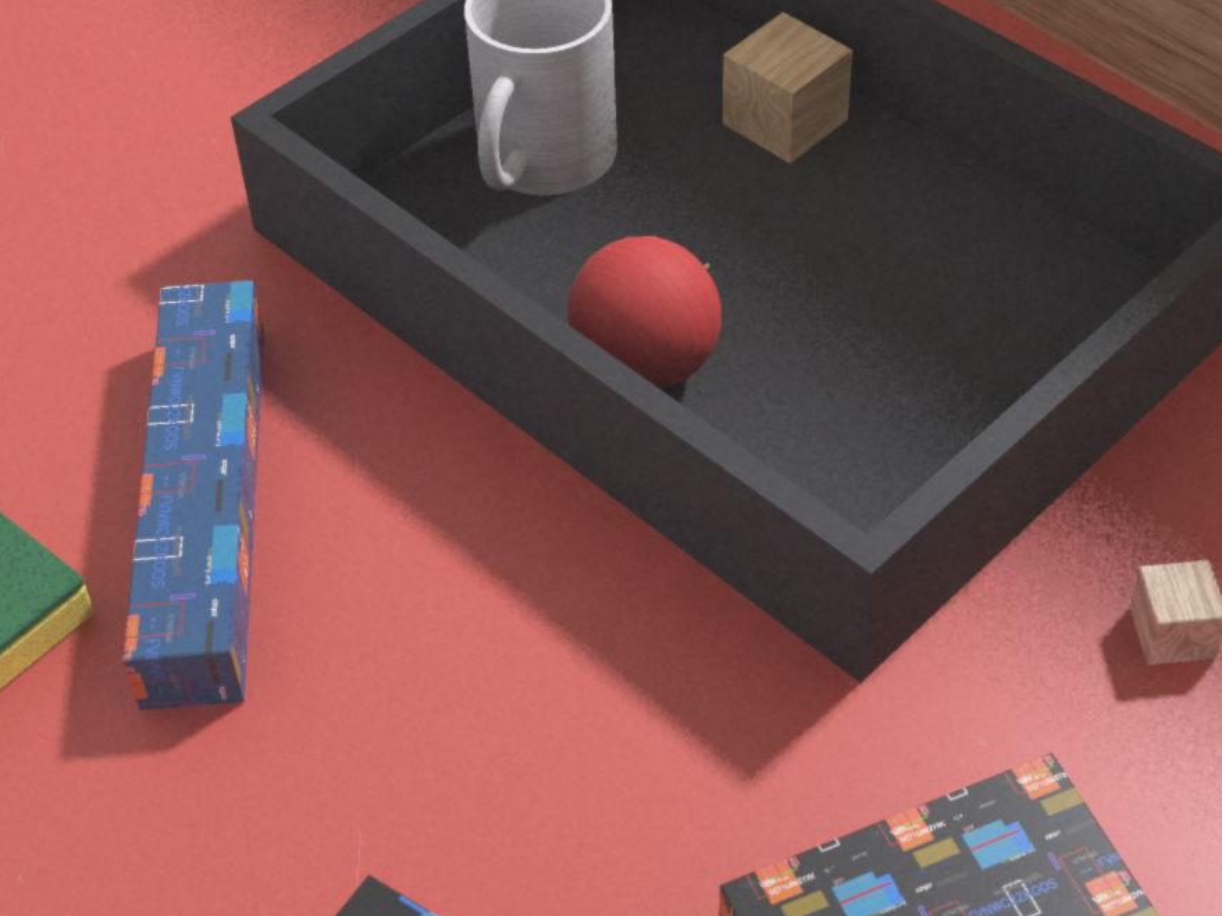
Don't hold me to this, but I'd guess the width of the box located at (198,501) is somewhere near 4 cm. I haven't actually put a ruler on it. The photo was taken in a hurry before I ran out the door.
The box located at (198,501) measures 5 cm across.
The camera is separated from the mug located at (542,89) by 104 cm.
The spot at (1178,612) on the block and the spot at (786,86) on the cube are 34 cm apart.
